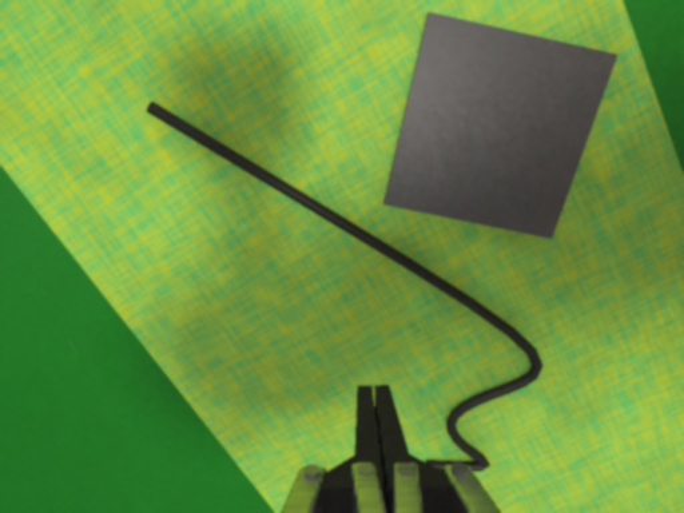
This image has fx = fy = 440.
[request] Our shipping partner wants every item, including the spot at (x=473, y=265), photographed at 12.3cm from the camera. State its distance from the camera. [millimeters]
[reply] Around 252 millimeters
